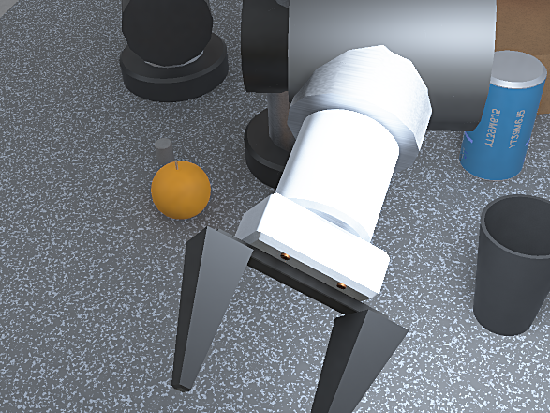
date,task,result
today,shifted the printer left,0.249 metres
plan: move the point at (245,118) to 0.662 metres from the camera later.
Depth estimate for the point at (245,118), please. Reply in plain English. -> The point at (245,118) sits about 0.841 metres away.
